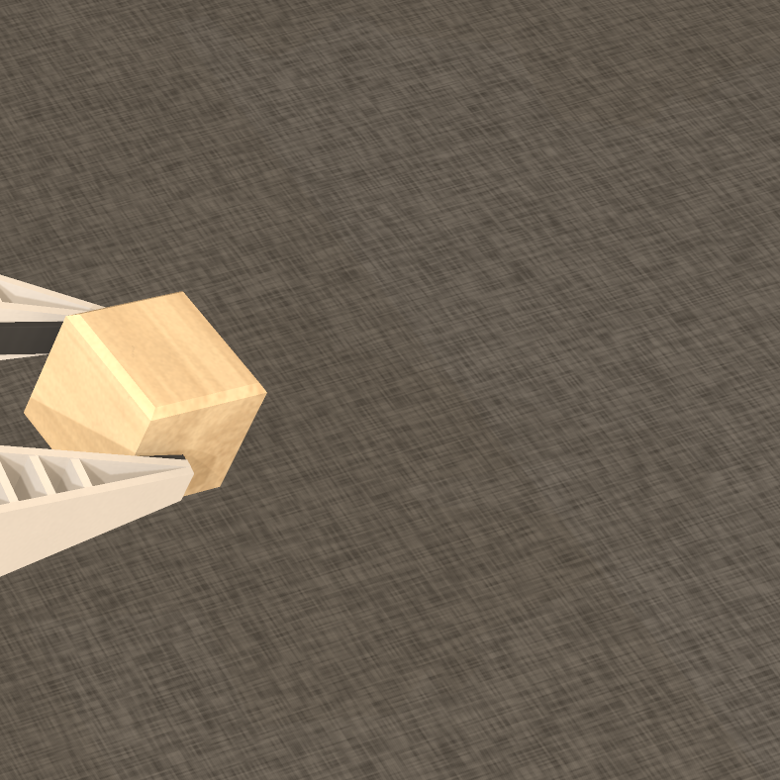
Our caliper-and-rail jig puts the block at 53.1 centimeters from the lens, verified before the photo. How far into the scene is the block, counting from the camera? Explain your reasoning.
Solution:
Depth ≈ 53.1 cm (given)
No estimate is needed, so the answer is 53.1 cm.
